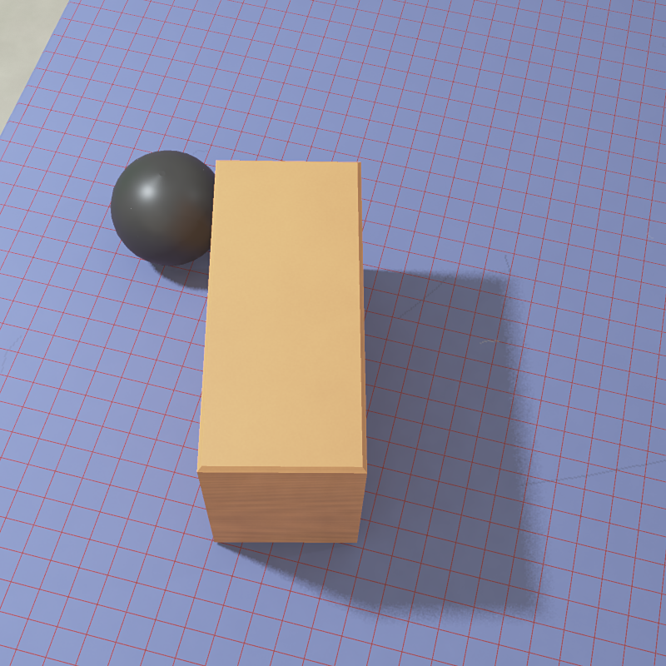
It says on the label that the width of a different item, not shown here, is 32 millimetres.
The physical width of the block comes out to 49 millimetres.
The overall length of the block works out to 129 millimetres.
